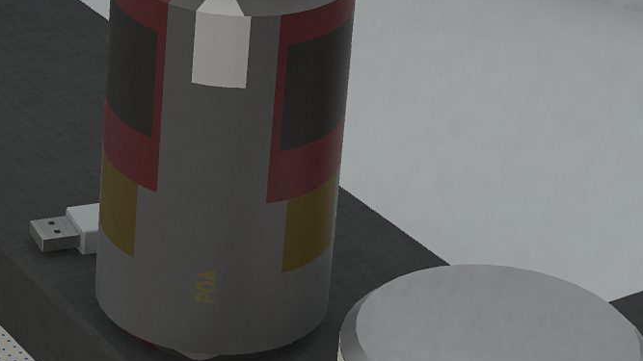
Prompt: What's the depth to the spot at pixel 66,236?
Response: 98.1 cm

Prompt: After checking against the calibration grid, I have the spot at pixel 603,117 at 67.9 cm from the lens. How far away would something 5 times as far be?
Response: 339.5 cm

